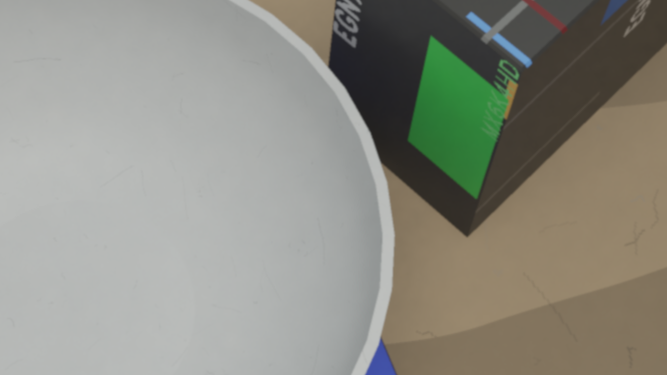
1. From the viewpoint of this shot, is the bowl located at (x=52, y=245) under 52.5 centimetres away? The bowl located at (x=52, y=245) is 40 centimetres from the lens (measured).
Yep.
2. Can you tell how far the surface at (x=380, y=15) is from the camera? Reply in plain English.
It's 36.2 centimetres away.
